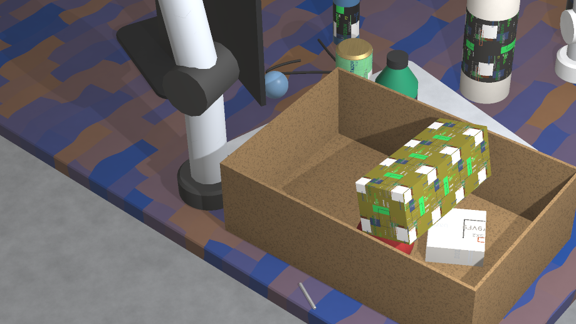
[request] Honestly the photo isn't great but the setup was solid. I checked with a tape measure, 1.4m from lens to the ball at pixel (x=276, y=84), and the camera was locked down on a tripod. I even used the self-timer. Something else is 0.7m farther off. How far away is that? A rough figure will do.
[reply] It works out to 2.1m.
